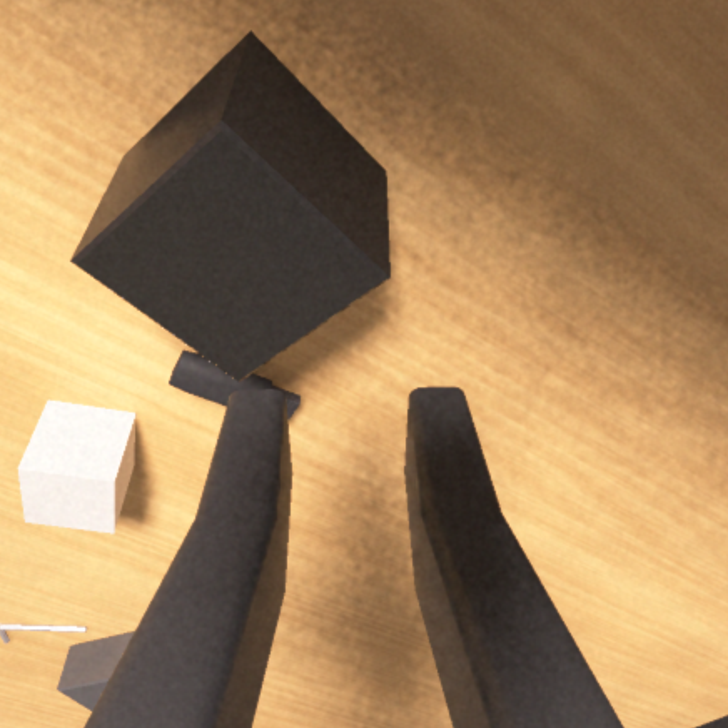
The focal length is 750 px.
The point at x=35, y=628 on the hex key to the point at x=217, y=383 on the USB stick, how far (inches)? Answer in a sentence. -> In the real scene, the point at x=35, y=628 on the hex key and the point at x=217, y=383 on the USB stick are separated by 8.9 inches, point to point.
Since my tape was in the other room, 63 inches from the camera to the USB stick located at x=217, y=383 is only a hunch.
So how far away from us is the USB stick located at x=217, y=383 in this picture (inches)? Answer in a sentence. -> The camera sees the USB stick located at x=217, y=383 at a depth of 10.2 inches.
